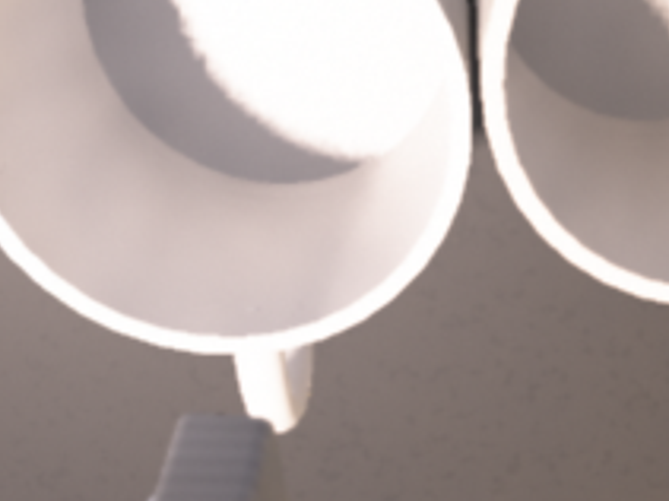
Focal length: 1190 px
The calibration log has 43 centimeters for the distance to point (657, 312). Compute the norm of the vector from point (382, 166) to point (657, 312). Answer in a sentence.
Going straight from point (382, 166) to point (657, 312) covers 12 centimeters.

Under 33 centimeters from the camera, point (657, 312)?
no

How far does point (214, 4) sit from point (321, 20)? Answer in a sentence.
From point (321, 20) to point (214, 4) it is 3 centimeters.

